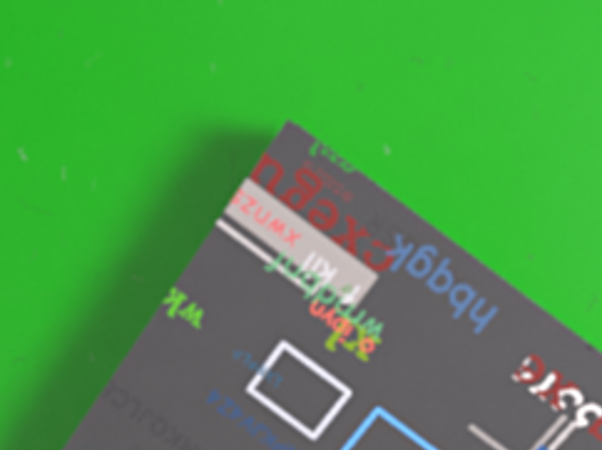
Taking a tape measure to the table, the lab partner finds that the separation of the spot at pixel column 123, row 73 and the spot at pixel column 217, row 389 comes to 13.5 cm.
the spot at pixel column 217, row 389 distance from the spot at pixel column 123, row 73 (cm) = 13.5
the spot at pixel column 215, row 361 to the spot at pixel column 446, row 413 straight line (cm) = 9.5
